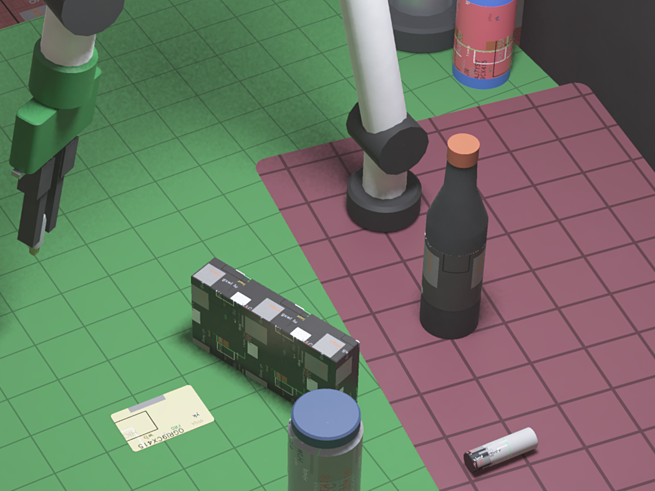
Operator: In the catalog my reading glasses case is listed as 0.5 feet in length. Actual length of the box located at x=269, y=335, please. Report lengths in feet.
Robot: approximately 0.6 feet
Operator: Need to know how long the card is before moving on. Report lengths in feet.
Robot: approximately 0.3 feet
